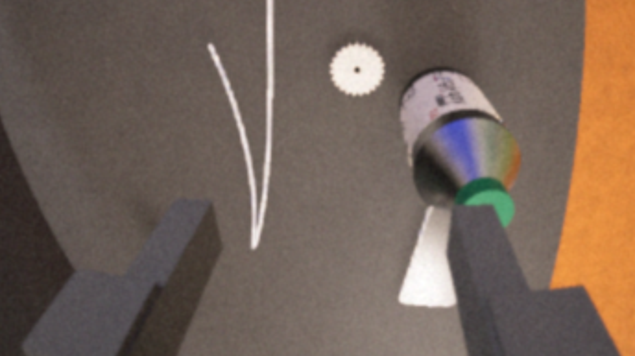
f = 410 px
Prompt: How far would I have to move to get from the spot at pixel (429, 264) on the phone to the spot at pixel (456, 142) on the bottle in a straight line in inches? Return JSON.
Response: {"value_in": 8.8}

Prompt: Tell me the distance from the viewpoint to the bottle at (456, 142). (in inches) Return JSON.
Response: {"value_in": 8.6}

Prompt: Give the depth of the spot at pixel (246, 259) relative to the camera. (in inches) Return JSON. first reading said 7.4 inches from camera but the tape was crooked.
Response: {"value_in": 17.2}

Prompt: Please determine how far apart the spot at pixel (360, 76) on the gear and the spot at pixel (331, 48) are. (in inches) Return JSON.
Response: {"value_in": 1.3}

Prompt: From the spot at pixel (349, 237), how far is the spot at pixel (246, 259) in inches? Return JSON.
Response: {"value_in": 4.6}

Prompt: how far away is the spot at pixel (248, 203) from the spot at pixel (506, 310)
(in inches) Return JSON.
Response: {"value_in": 13.6}

